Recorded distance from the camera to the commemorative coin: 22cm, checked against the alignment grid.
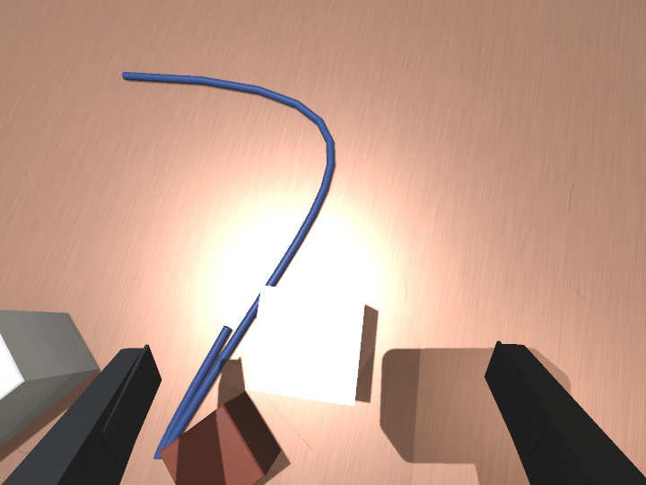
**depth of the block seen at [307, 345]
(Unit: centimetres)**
13.5cm.

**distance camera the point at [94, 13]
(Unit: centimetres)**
22.4cm.

